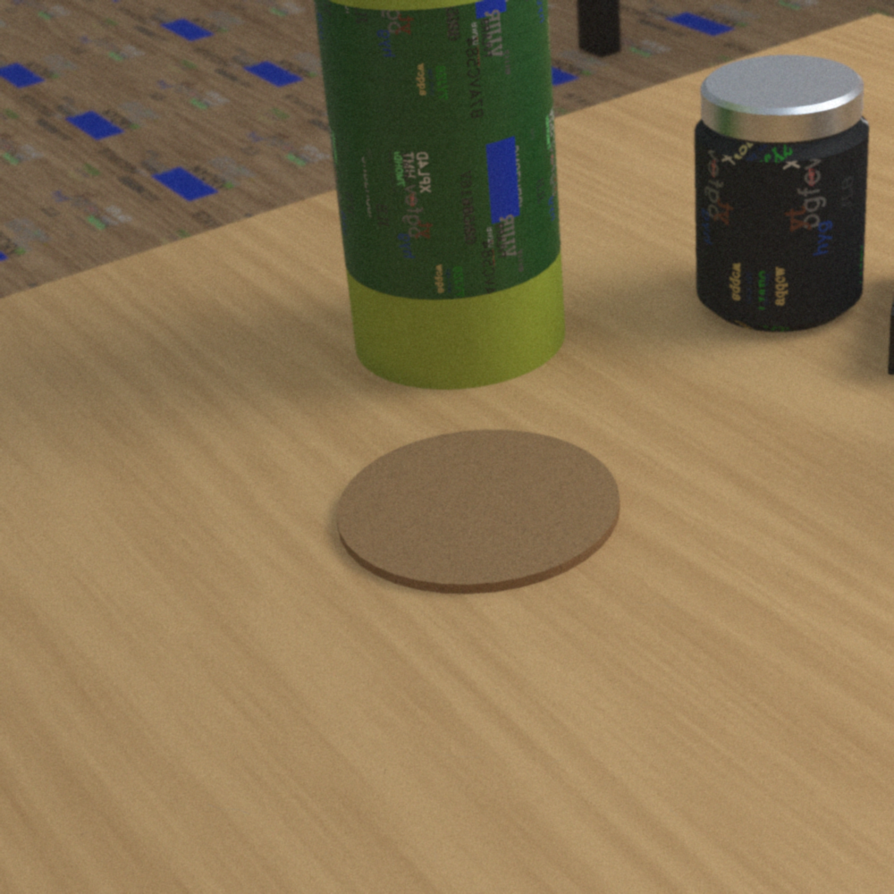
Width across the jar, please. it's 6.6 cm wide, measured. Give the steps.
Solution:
True size = 6.6 cm, as given
So the width is 6.6 cm.
